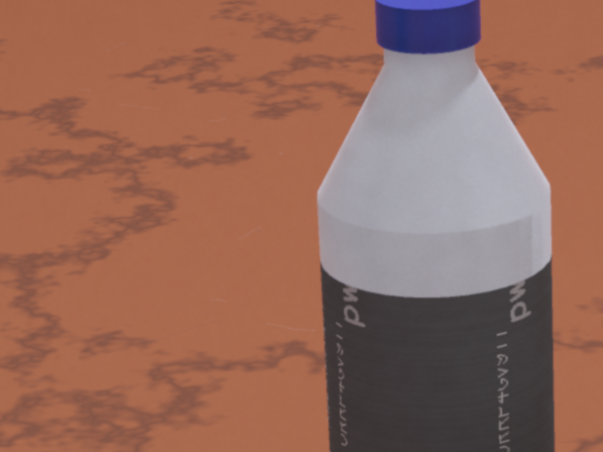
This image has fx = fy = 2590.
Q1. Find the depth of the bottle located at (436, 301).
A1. 728 mm.

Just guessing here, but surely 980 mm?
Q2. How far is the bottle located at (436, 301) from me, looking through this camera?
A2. 728 mm.

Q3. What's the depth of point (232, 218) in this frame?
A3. 1130 mm.

